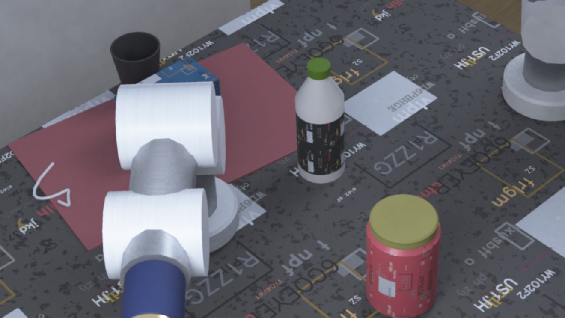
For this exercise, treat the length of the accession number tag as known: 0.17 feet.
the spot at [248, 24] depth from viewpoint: 6 feet.
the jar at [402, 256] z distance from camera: 5 feet.
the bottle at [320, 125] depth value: 5 feet.
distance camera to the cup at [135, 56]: 6 feet.
